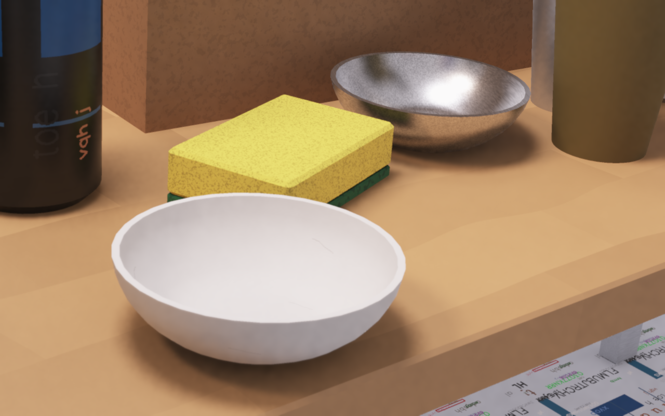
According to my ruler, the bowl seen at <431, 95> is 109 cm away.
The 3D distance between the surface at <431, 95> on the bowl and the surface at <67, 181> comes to 35.1 cm.
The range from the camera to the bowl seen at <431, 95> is 109 cm.
